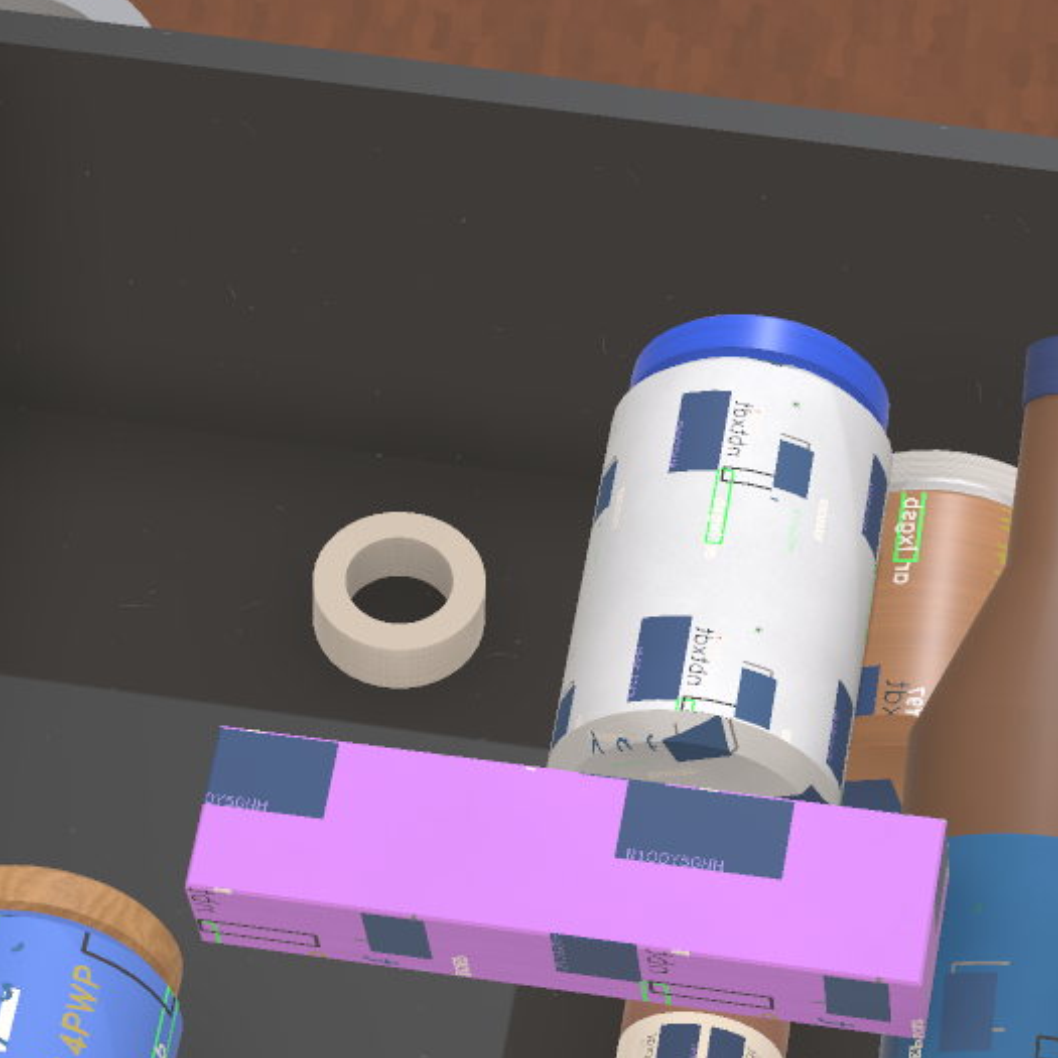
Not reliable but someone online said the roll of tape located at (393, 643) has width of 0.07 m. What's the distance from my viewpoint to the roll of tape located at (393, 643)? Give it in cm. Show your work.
Real span ≈ 5.0 cm
Opposite edges: (315, 599), (484, 599)
Apparent span = 484 - 315 = 169 px
Focal length ≈ 5710 px
Distance from the camera = focal length · real span / apparent span = 5710 · 5.0 / 169 = 168.9 cm
